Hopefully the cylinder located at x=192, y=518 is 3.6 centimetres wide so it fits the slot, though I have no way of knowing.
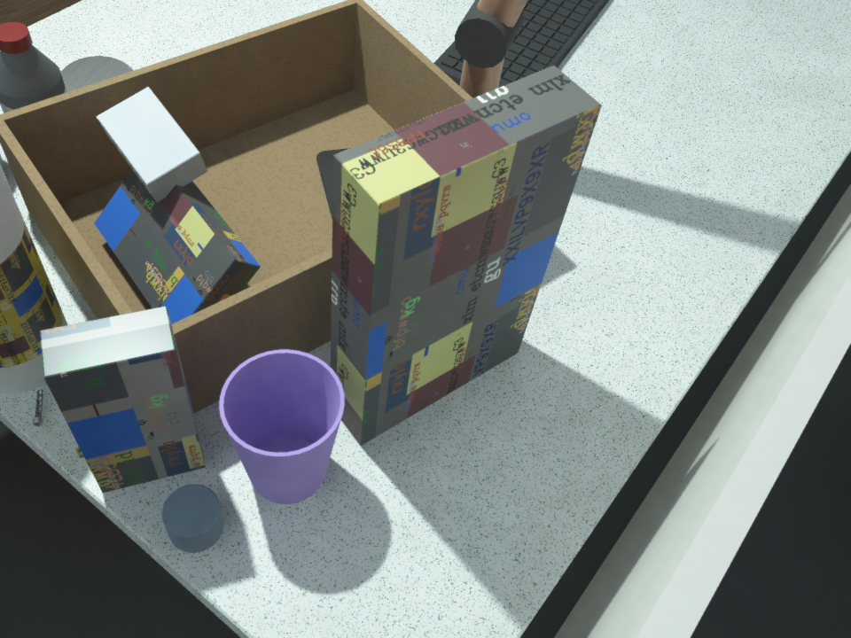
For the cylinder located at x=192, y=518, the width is 4.1 centimetres.
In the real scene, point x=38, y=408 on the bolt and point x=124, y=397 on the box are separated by 17.5 centimetres, point to point.
